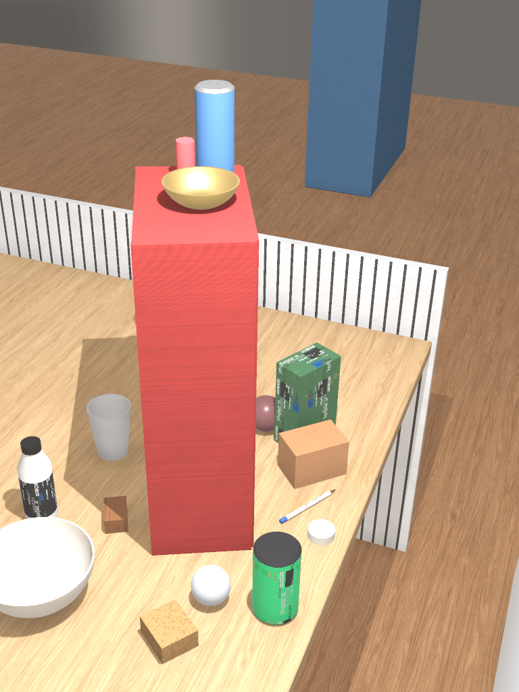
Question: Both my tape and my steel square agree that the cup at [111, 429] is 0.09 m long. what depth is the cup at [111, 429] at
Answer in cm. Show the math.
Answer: Actual size = 9.0 cm (as stated)
Endpoints: (108, 394), (108, 460)
Apparent size = 460 - 394 = 66 px
Focal length ≈ 880 px
Distance from the camera = focal length · actual size / apparent size = 880 · 9.0 / 66 = 120.0 cm
